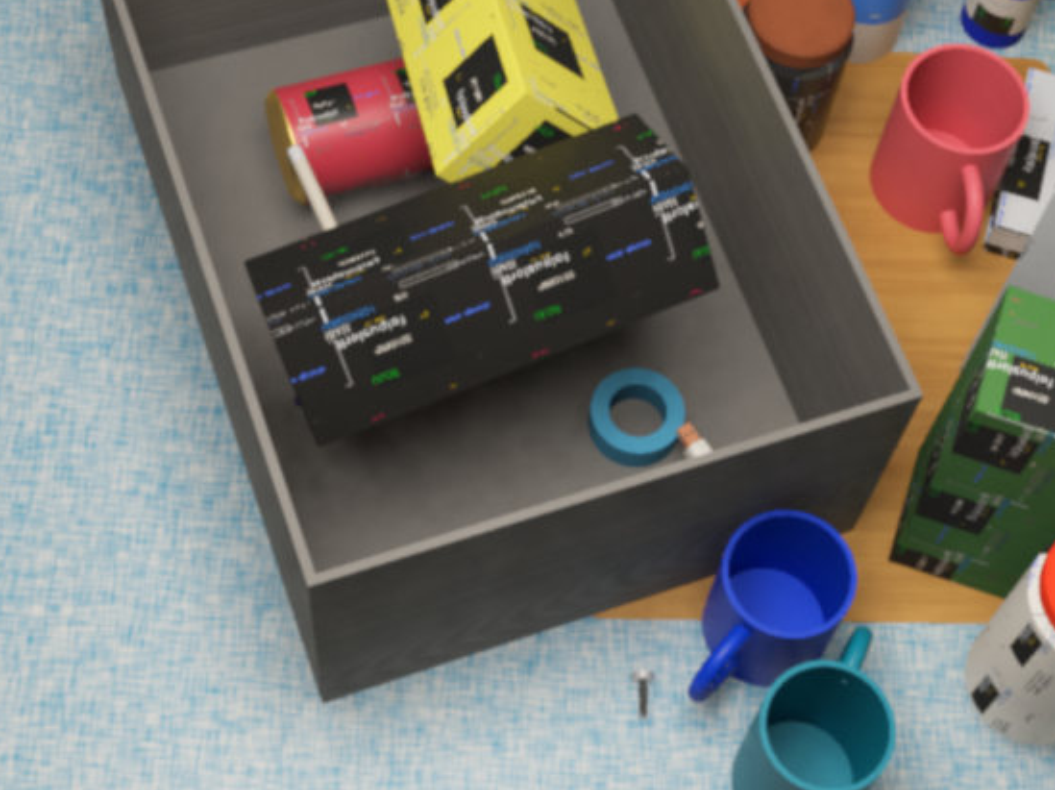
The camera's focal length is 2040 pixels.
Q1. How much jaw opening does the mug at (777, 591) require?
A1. Maybe 6.7 centimetres.

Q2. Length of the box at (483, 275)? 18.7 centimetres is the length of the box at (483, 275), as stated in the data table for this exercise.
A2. It's 18.7 centimetres, as stated.

